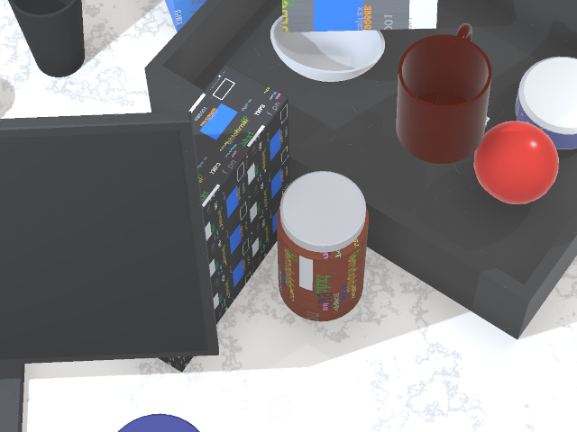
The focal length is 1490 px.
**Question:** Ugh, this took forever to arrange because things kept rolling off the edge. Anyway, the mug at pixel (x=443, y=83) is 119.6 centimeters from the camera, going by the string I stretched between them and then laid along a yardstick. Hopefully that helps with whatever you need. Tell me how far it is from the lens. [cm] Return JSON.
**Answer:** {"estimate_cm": 119.6}

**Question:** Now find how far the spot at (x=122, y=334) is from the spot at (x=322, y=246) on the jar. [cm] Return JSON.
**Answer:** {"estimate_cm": 15.3}

